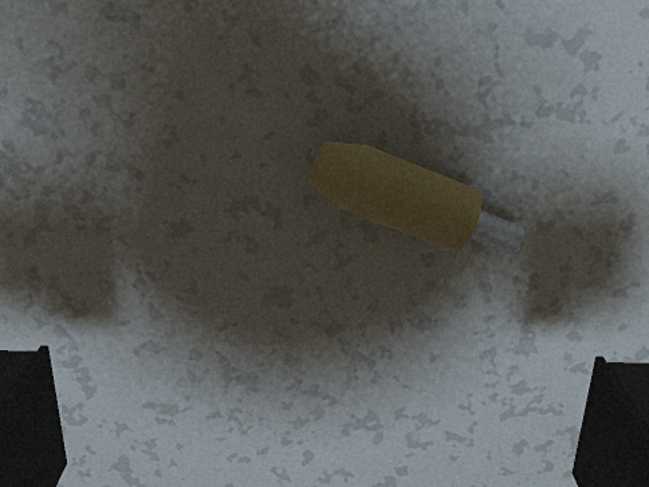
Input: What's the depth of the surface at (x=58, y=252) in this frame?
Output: Its depth is about 130 mm.
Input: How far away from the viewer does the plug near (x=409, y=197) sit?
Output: Looks like 115 mm.
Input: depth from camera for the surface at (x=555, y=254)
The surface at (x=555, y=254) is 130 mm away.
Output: I'll go with the given 130 mm.
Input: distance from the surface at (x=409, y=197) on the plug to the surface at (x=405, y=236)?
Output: 16 mm
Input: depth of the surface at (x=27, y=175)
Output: The depth is 121 mm.
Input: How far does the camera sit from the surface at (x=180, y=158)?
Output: 121 mm.
